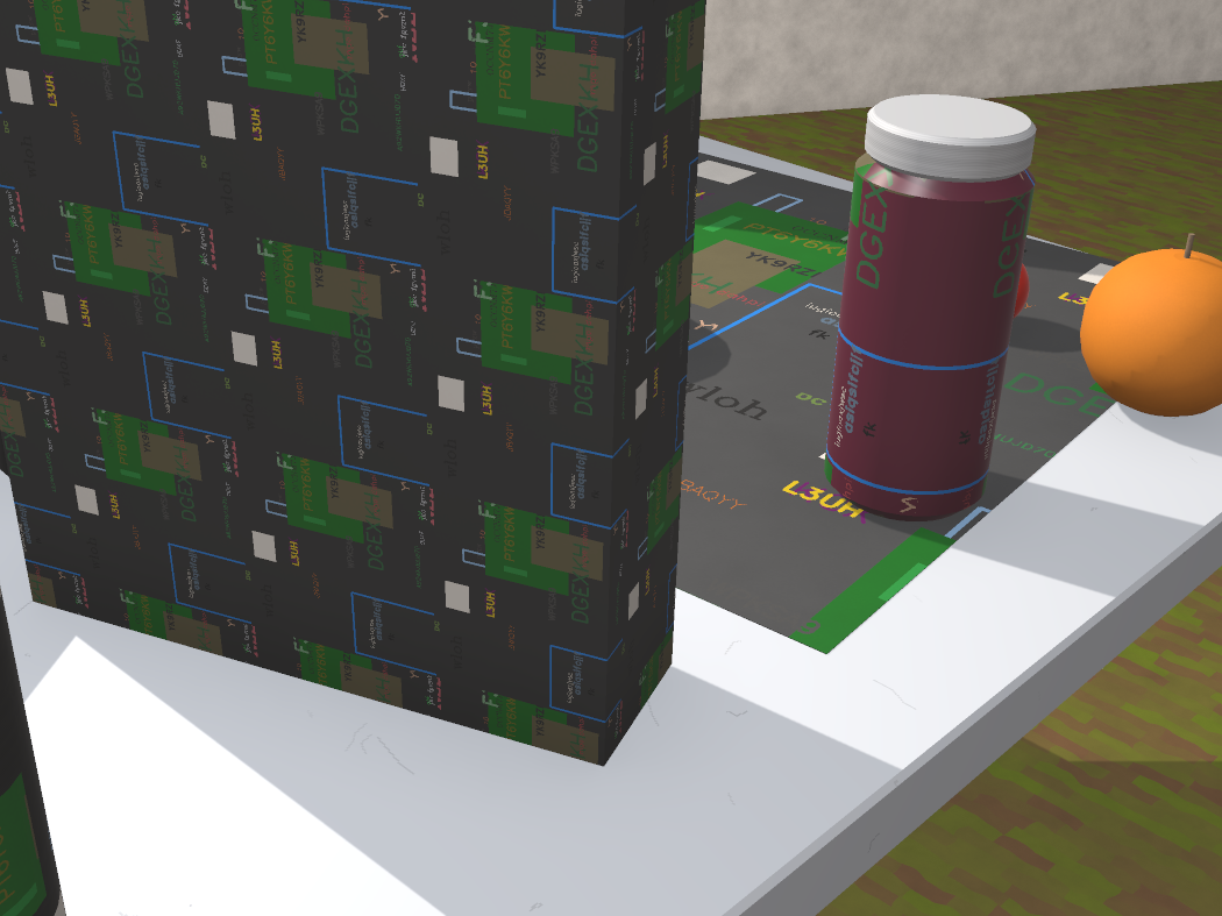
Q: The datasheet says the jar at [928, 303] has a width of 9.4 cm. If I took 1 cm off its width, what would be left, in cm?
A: 8.4 cm
